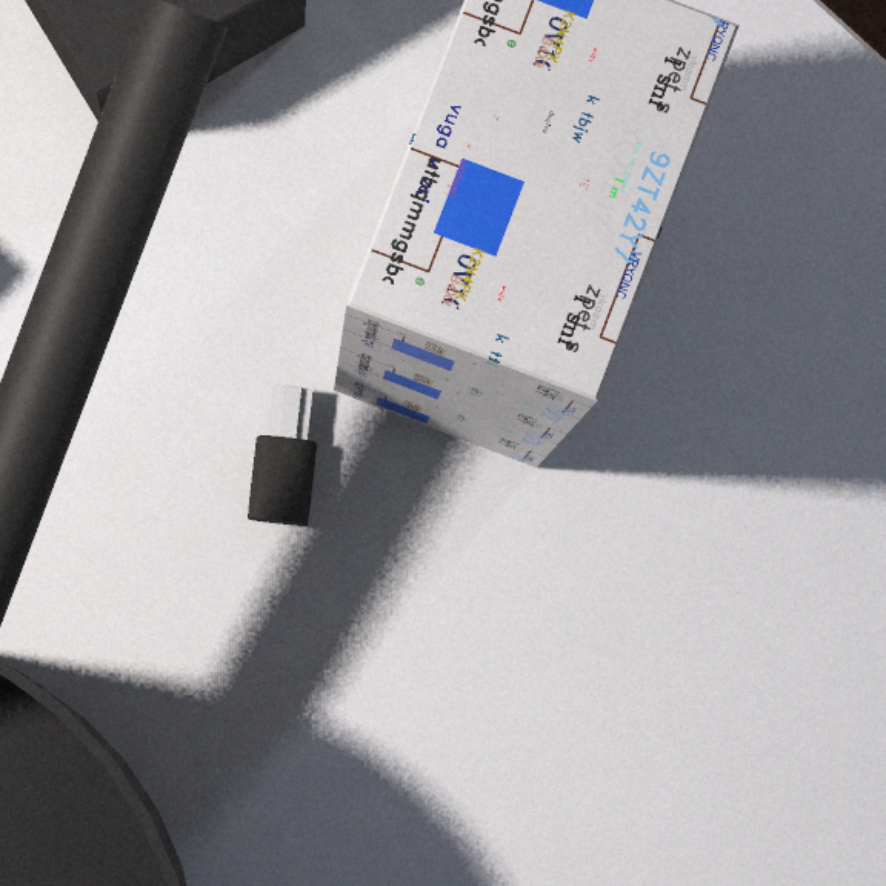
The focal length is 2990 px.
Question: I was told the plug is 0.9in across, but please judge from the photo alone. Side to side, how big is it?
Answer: 0.7in

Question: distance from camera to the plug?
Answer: 33.7in

